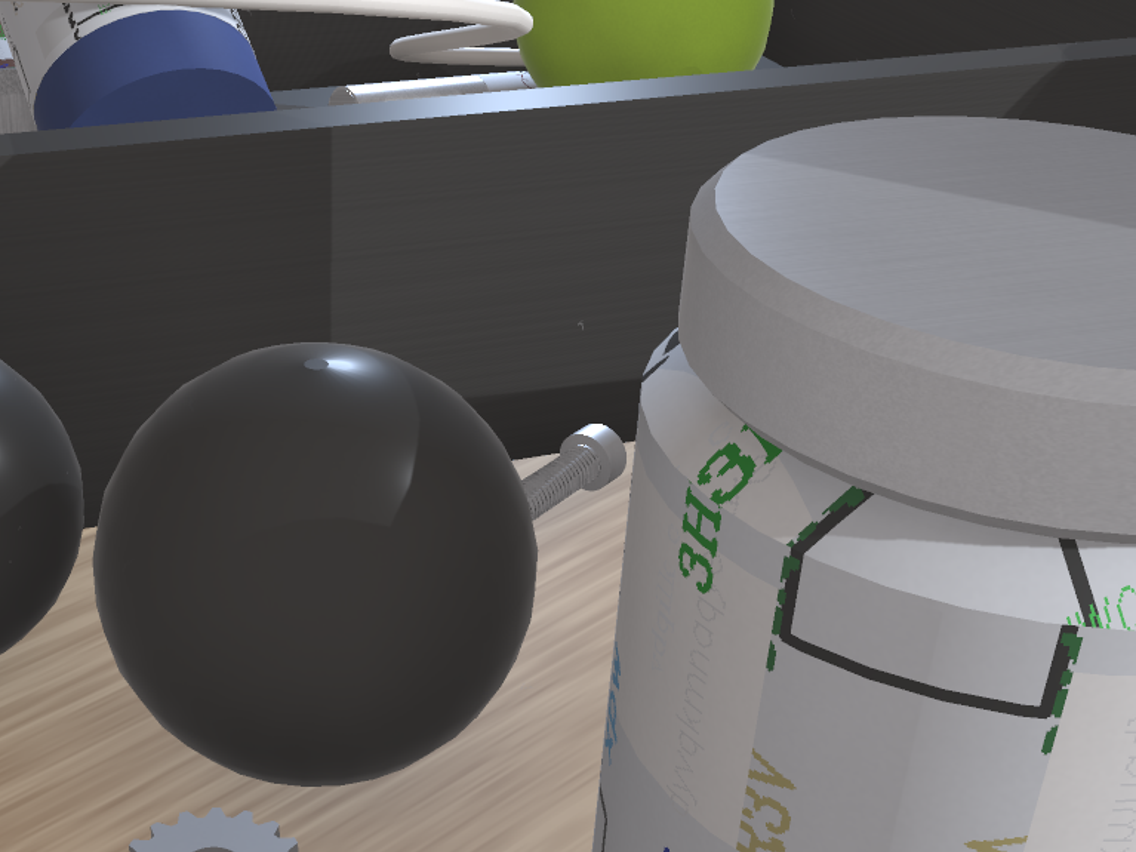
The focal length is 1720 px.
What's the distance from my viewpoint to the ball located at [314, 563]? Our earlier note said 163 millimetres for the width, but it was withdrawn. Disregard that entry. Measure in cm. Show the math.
Actual span ≈ 6.4 cm
Opposite edges: (119, 462), (512, 666)
Apparent span = sqrt((512 - 119)^2 + (666 - 462)^2) = 443 px
Depth = focal length * actual span / apparent span = 1720 * 6.4 / 443 = 24.8 cm
